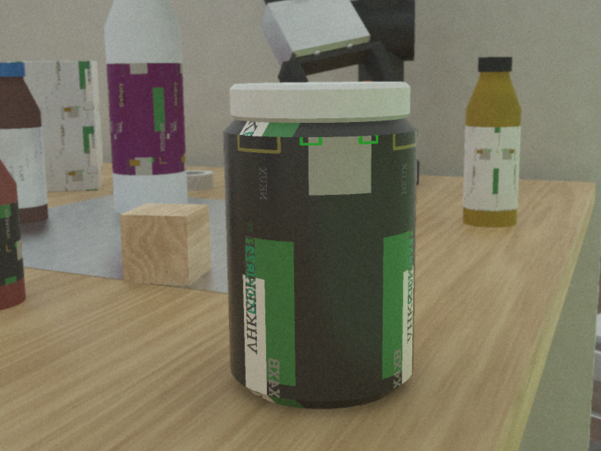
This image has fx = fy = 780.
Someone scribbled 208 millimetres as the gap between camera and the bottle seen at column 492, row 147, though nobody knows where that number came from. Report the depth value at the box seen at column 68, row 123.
The camera is 946 millimetres from the box seen at column 68, row 123.

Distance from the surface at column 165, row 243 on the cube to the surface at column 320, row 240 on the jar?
Straight line: 232 millimetres.

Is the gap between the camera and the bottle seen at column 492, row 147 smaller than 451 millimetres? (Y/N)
N

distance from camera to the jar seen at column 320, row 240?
I'd say 309 millimetres.

